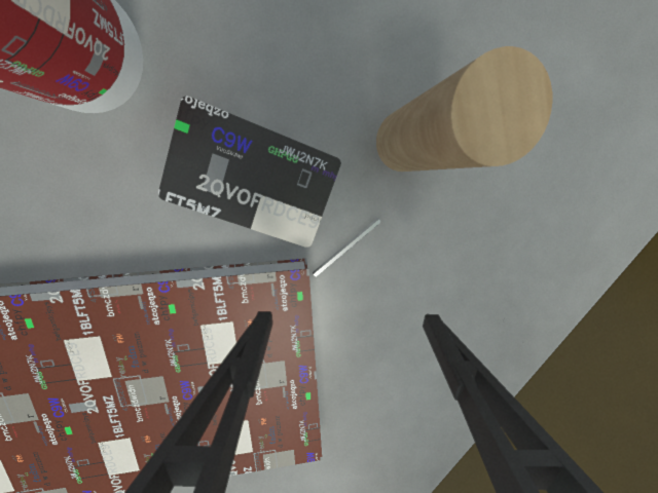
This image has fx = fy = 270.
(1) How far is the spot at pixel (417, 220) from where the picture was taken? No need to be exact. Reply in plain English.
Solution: About 17 cm from the camera.
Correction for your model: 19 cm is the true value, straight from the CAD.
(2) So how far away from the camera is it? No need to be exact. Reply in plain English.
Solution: I'll go with the given 19 cm.
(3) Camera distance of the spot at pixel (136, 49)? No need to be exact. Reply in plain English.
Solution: 14 cm.
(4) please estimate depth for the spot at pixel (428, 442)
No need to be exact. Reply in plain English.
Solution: The depth is 24 cm.
